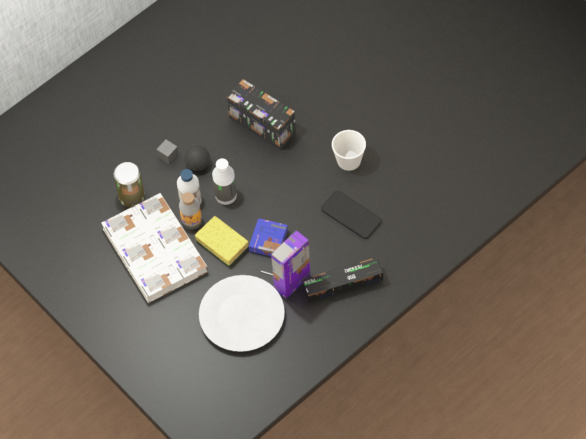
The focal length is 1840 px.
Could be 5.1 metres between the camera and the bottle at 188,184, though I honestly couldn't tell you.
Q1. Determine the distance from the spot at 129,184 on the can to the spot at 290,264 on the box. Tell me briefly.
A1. Looks like 0.47 metres.

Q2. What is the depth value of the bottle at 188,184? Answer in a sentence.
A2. It's 4.57 metres away.

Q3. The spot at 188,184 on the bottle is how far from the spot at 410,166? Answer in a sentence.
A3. It comes to 0.58 metres.

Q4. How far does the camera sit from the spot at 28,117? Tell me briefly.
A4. About 4.81 metres from the camera.

